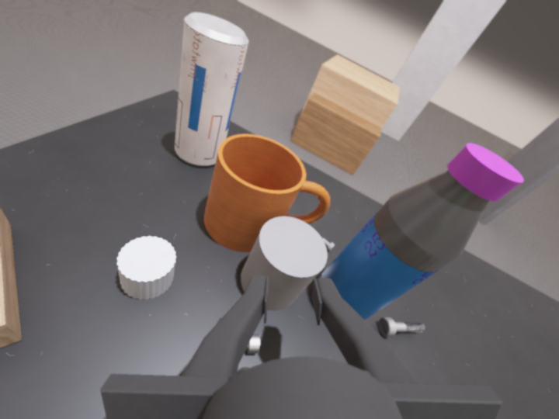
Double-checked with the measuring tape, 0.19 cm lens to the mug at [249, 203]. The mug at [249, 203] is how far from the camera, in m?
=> I think there's been a mix-up: it looks like 0.192 metres, not 0.19 cm.
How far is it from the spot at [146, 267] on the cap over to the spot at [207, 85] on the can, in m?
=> approx. 0.158 metres
